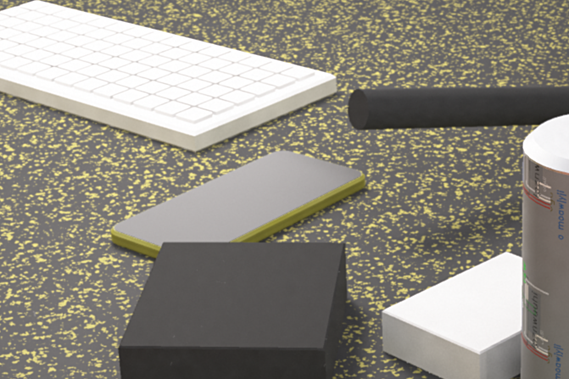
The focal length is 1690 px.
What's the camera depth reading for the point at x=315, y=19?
126.4cm

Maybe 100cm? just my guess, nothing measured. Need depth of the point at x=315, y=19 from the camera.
126.4cm

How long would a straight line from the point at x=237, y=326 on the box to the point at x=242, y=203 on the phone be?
18.9cm

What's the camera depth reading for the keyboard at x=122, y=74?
111.3cm

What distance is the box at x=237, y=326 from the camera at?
74.6cm

